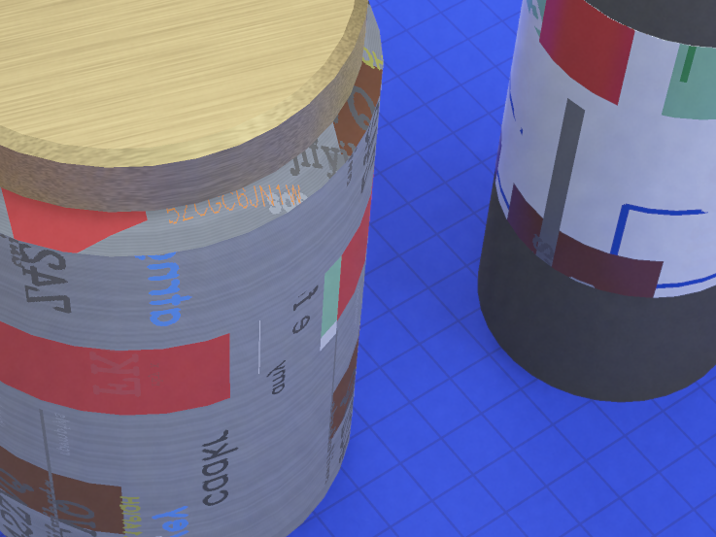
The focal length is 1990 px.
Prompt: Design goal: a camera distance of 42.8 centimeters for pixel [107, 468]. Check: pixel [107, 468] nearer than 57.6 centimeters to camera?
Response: yep

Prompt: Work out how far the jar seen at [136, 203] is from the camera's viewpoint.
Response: 30.9 centimeters

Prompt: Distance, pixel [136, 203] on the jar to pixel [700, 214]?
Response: 12.8 centimeters

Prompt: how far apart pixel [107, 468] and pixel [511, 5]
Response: 19.9 centimeters

